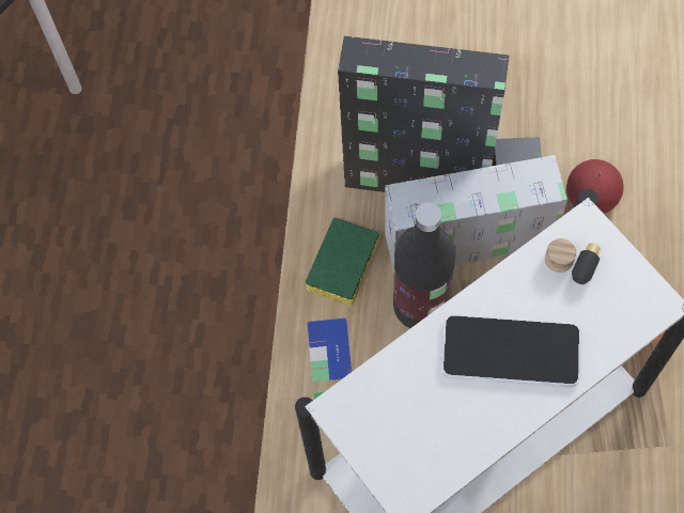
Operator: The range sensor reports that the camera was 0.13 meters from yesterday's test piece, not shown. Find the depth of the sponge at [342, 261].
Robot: Estimated at 1.74 meters.
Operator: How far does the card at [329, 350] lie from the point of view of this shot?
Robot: 1.72 meters or so.
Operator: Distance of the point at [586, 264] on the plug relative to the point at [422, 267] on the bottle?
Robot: Around 0.22 meters.
